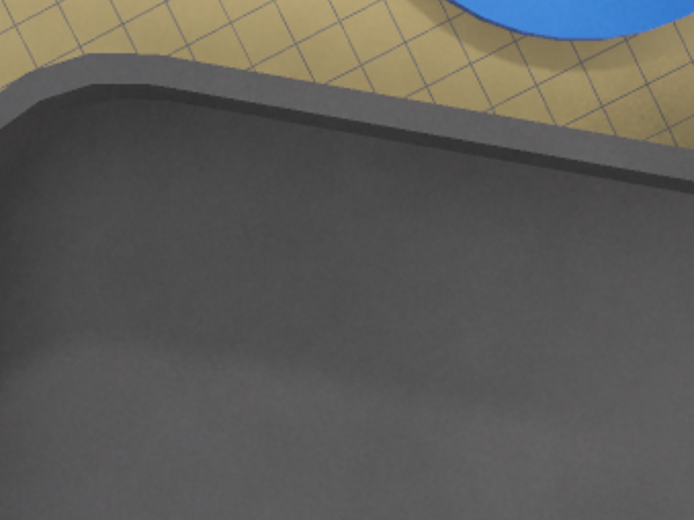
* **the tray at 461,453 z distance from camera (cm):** 25
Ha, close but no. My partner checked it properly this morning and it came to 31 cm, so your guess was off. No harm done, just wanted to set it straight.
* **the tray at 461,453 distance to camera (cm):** 31
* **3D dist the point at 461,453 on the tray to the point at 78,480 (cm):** 10
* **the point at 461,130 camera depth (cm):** 27
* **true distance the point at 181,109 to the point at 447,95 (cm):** 7
